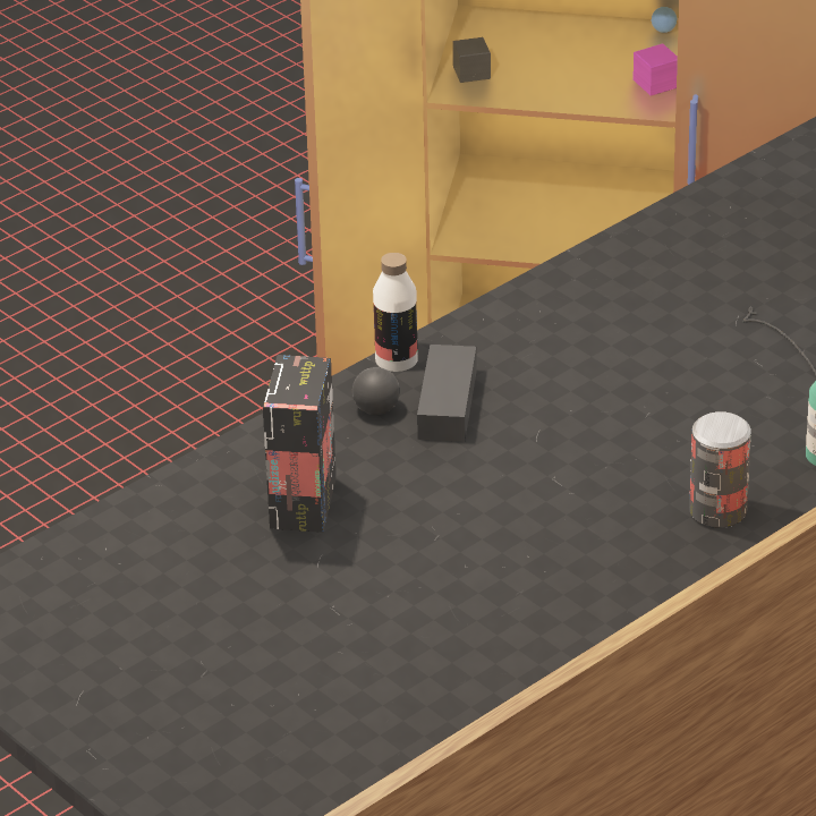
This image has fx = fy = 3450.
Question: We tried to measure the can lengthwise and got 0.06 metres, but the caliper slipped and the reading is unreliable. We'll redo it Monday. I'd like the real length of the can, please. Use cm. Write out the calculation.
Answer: Depth ~ 389.7 cm
Endpoints: (718, 527), (722, 412)
Span in pixels = sqrt((722 - 718)**2 + (527 - 412)**2) = 115 px
True span = depth * span in pixels / focal length = 389.7 * 115 / 3450 = 13.0 cm
